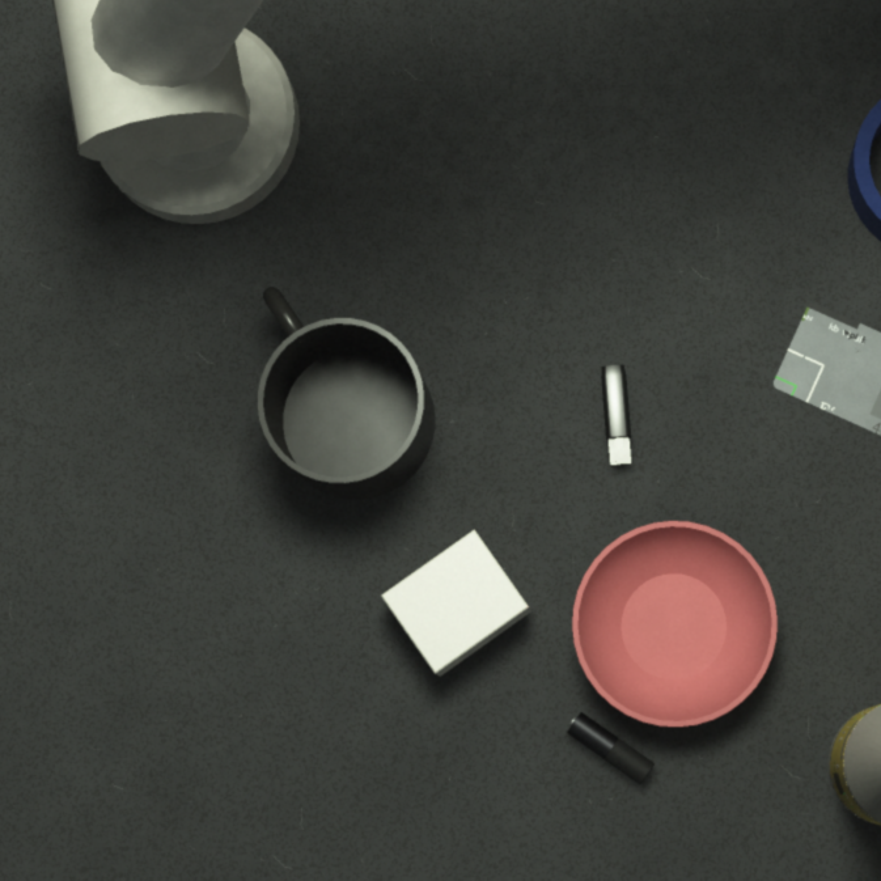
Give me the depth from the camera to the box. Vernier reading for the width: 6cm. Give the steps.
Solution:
Physical size = 6.0 cm (your figure)
Opposite edges: (410, 636), (502, 571)
Size in pixels = √((502 - 410)² + (636 - 571)²) = 113 px
Focal length ≈ 2910 px
Distance from the camera = focal length · physical size / size in pixels = 2910 · 6.0 / 113 = 154.5 cm
